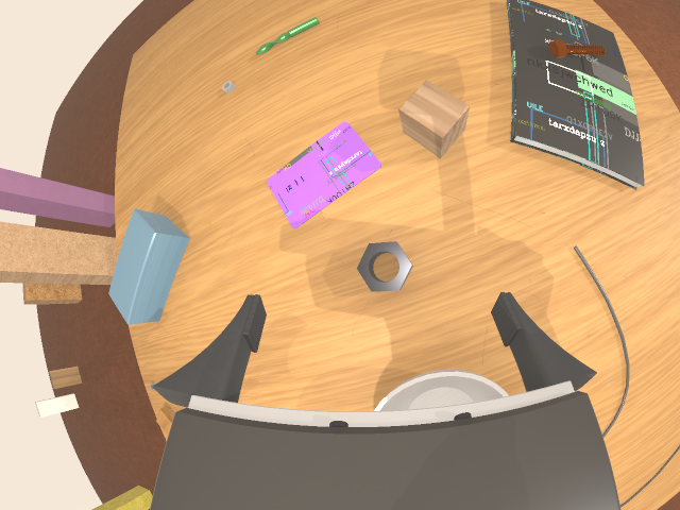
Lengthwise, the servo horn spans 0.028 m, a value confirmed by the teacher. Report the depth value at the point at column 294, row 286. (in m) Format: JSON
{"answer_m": 0.217}
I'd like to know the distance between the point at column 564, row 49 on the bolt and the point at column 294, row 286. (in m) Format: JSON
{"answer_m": 0.312}
